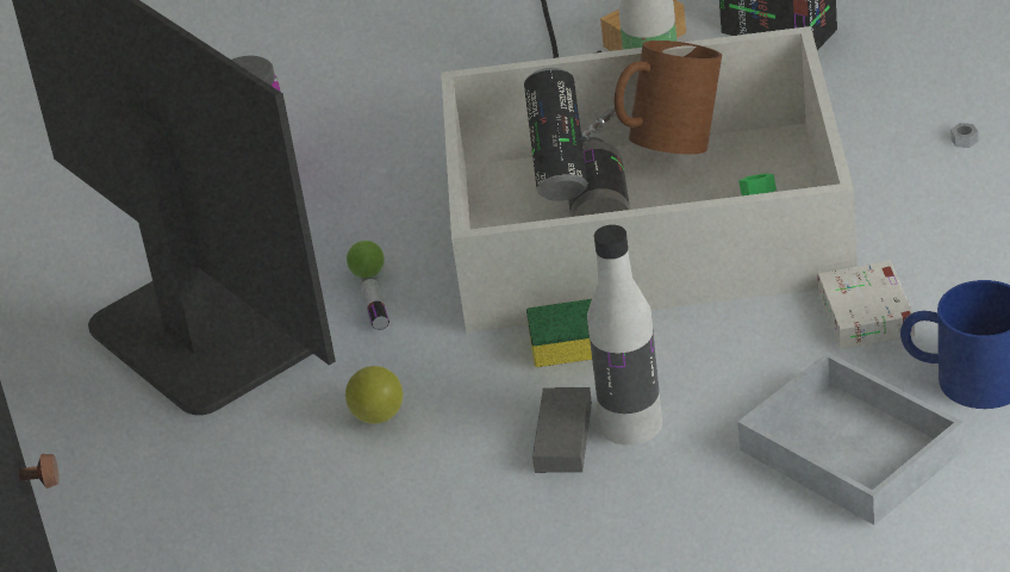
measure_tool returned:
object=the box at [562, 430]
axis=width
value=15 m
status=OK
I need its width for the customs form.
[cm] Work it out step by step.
15 m can't be right, so I'll go by the picture.
Depth ~ 258.3 cm
Opposite edges: (537, 426), (587, 433)
Apparent span = sqrt((587 - 537)**2 + (433 - 426)**2) = 50 px
Focal length ~ 2710 px
True span = depth * apparent span / focal length = 258.3 * 50 / 2710 = 4.8 cm
